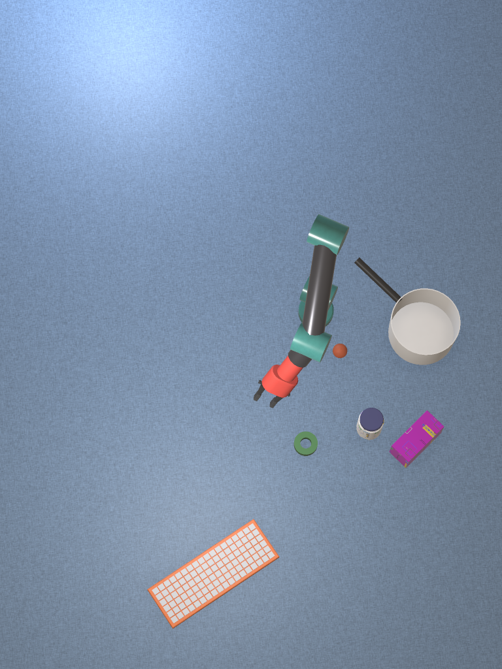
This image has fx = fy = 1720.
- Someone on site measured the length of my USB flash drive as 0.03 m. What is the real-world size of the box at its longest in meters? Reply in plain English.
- I'd say 0.16 m.
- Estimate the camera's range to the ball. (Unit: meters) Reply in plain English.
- 4.97 m.
